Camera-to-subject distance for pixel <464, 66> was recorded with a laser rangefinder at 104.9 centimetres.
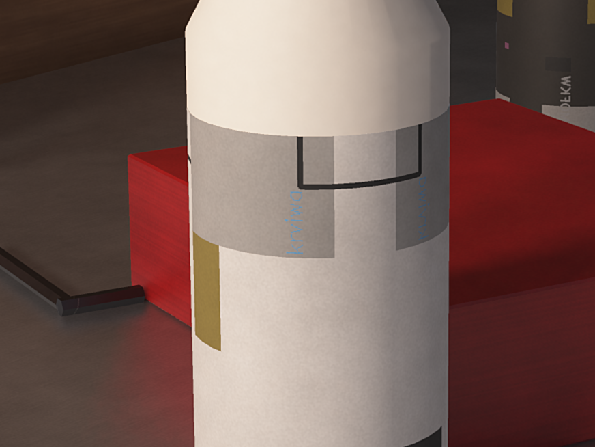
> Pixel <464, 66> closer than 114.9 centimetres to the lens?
Yes
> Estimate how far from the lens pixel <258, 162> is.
About 52.6 centimetres
